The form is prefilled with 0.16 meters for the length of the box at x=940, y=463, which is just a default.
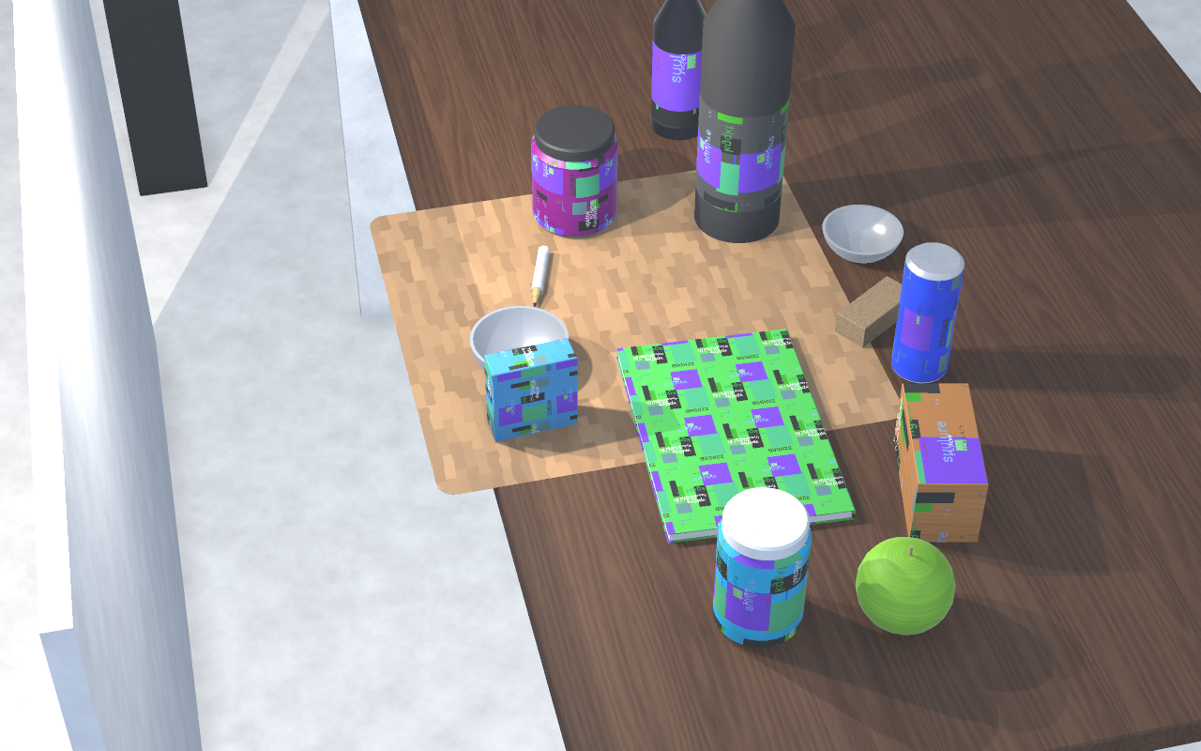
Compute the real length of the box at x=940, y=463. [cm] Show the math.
Distance ~ 174.2 cm
Edge pixels: (929, 383), (953, 541)
Apparent span = sqrt((953 - 929)**2 + (541 - 383)**2) = 160 px
Focal length ~ 1990 px
Real span = distance * apparent span / focal length = 174.2 * 160 / 1990 = 14.0 cm
